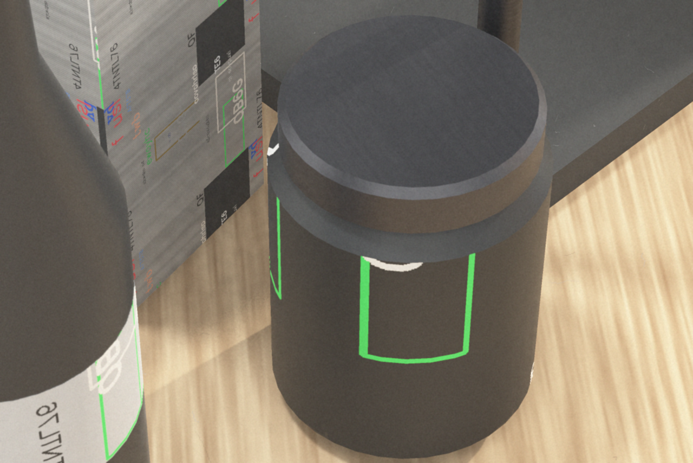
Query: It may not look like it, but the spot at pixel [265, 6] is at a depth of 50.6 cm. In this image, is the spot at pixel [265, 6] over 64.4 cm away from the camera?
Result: No
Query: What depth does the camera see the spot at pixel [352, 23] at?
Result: About 50.2 cm
